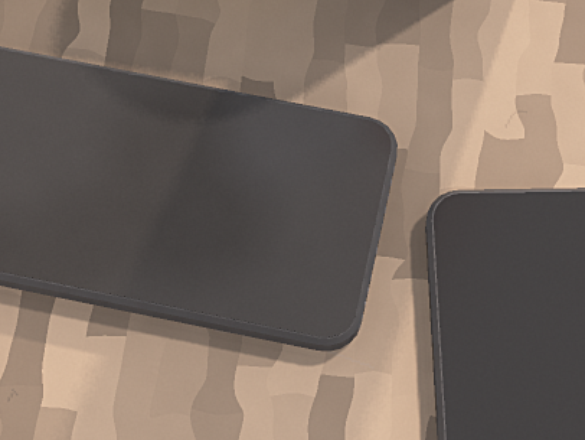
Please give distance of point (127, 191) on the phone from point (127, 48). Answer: About 56 mm.
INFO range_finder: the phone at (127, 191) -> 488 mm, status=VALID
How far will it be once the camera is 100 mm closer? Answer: 388 mm.
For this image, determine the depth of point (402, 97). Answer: About 511 mm.
